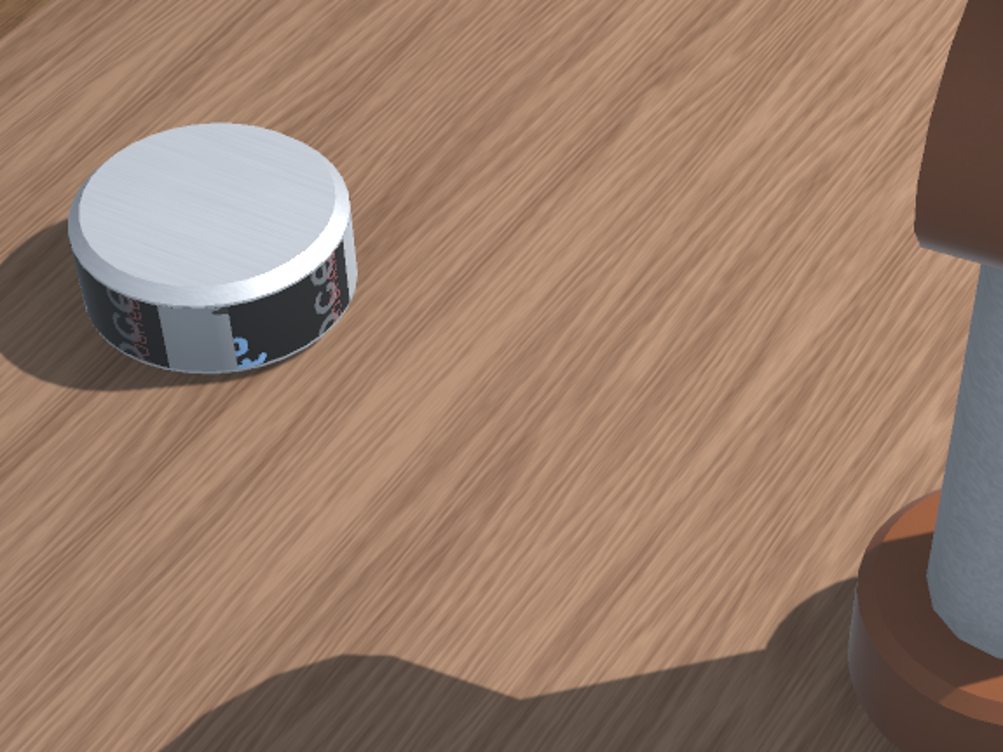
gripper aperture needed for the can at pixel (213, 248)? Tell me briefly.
roughly 8.2 centimetres

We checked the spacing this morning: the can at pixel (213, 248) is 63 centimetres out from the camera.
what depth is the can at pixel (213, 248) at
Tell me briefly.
From what you told me, 63 centimetres.

